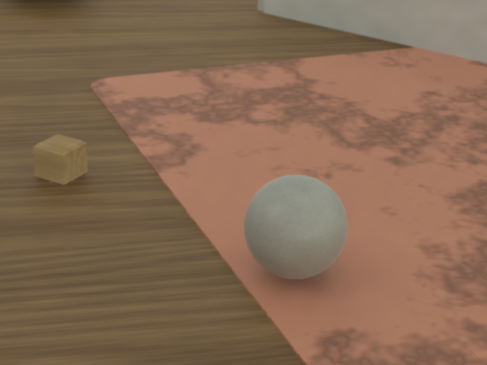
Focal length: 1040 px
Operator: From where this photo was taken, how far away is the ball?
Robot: 0.407 metres
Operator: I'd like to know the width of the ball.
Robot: 0.042 metres
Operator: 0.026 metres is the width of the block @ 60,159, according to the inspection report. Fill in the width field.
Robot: 0.026 metres
